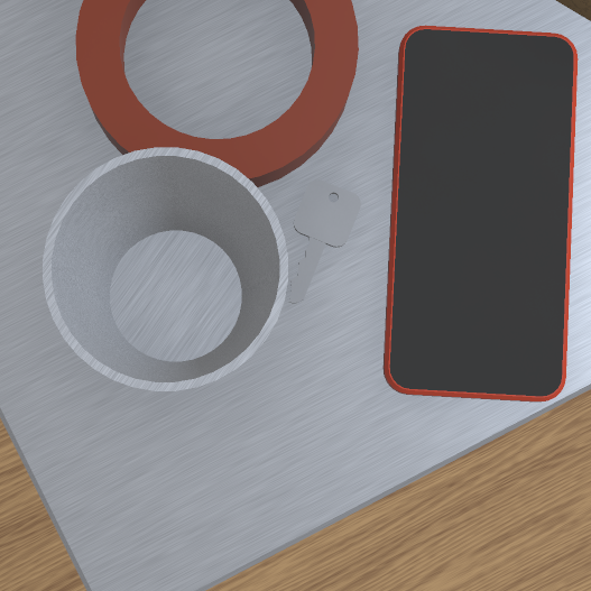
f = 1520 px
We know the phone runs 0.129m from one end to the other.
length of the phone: 0.129m.
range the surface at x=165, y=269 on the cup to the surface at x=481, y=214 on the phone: 0.111m.
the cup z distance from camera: 0.525m.
